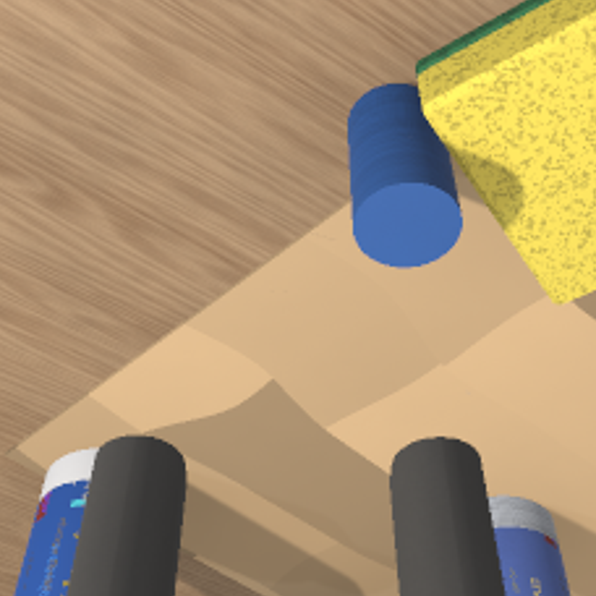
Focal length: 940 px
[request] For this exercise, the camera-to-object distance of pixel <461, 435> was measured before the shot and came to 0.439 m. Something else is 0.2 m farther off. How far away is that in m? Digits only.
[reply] 0.639
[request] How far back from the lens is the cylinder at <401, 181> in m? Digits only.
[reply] 0.271
